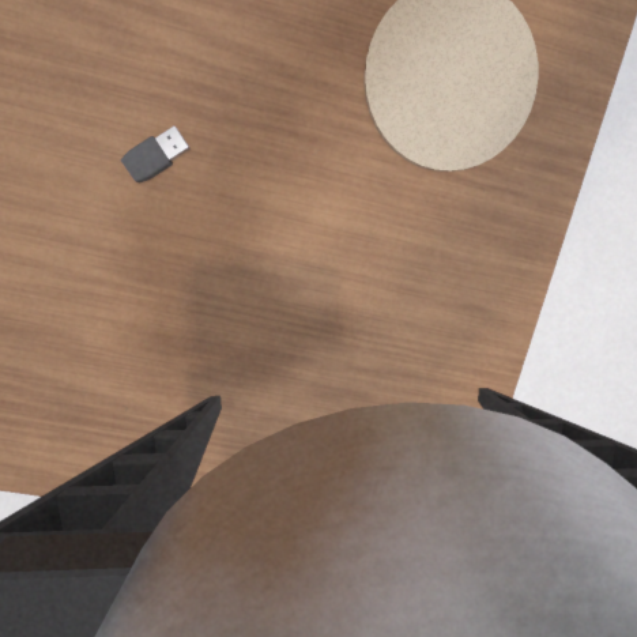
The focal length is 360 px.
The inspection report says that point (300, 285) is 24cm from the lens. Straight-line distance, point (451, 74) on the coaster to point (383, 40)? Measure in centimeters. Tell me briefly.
I get 4.6 cm.
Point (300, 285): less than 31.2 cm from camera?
Yes.
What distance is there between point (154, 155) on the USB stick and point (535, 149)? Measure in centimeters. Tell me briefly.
It comes to 24.2 cm.
